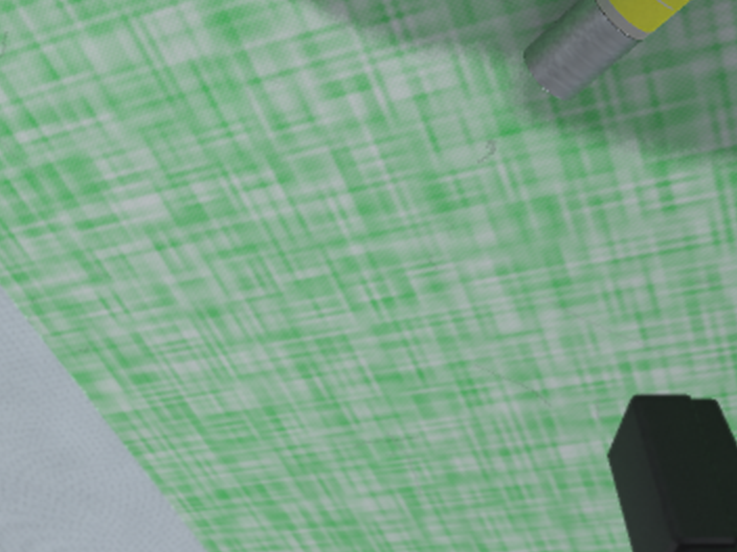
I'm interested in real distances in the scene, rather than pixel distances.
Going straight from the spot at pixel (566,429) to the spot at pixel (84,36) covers 0.178 m.
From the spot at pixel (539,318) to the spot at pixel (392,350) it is 0.041 m.
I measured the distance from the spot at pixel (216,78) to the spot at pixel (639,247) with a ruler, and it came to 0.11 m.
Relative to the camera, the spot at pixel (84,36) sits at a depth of 0.245 m.
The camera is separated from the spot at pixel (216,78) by 0.251 m.
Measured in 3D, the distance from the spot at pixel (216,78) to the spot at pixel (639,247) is 0.11 m.
